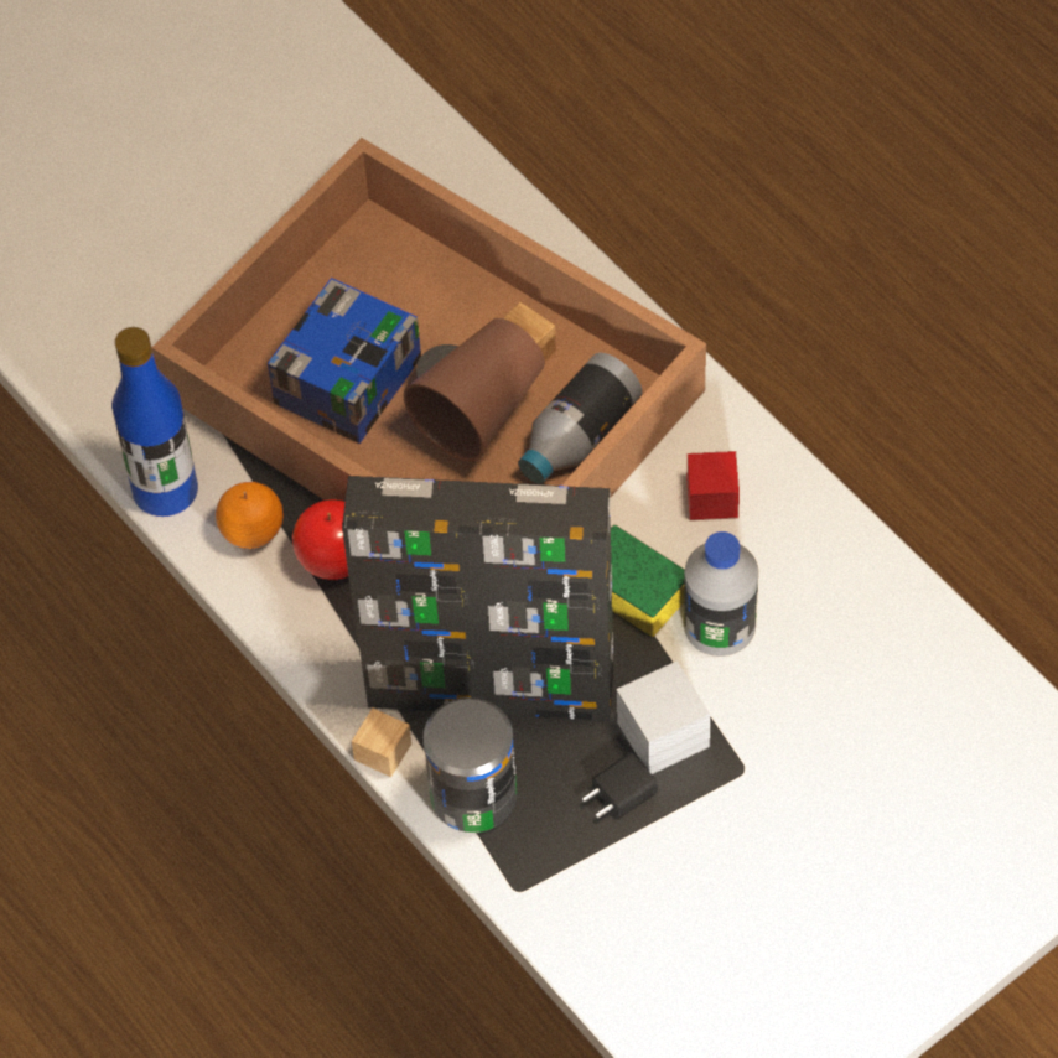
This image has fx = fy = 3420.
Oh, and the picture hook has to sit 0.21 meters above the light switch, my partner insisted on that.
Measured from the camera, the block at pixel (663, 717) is 2.9 meters away.
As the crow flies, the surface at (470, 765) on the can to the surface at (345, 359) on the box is 0.5 meters.
